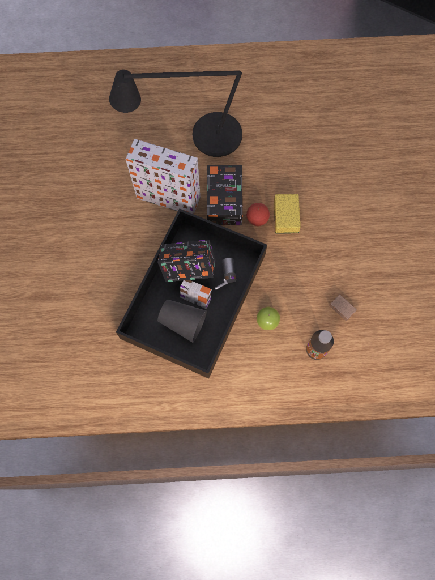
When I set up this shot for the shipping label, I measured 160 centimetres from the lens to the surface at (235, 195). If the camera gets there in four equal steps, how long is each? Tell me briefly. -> That would be 40 centimetres.
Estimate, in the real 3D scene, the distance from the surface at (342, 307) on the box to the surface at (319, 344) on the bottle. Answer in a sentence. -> A string stretched from the surface at (342, 307) on the box to the surface at (319, 344) on the bottle would measure 17 centimetres.
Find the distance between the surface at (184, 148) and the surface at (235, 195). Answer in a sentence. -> The direct distance between the surface at (184, 148) and the surface at (235, 195) works out to 23 centimetres.
